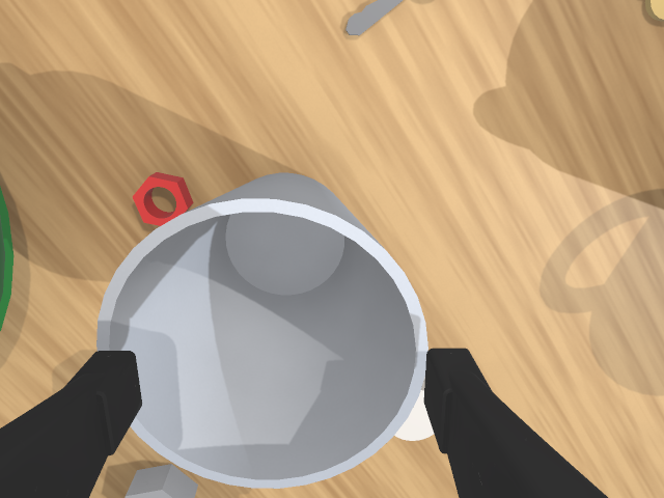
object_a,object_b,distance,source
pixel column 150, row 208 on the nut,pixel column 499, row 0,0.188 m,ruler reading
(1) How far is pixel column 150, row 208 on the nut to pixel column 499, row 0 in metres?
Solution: 0.188 m
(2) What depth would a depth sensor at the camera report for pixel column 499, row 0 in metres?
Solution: Around 0.221 m
